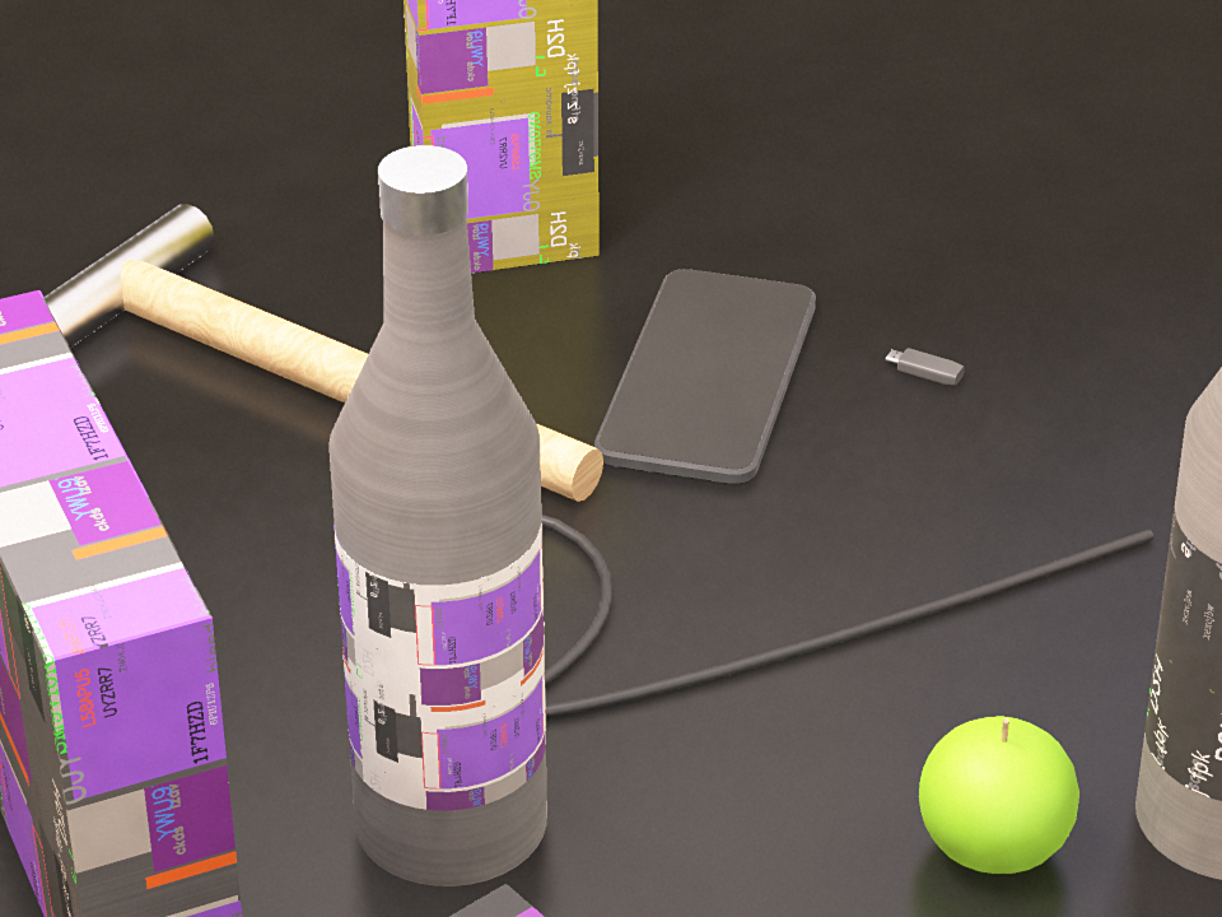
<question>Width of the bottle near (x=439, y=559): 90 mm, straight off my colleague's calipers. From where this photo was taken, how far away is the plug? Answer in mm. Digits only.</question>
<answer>1830</answer>
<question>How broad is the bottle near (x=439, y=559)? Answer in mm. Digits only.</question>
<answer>90</answer>
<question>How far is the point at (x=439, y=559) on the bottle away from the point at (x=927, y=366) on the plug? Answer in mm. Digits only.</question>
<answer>517</answer>
